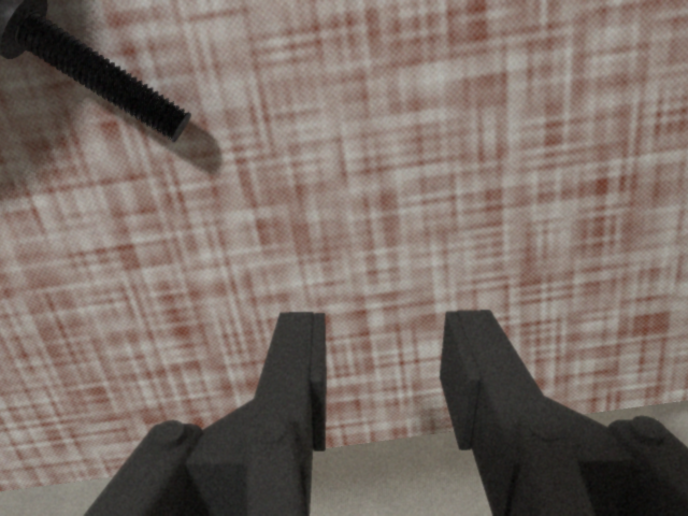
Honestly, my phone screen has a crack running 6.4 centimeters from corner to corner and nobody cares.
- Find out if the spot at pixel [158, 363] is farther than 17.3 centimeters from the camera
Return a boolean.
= true
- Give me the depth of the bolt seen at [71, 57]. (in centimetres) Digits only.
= 15.9
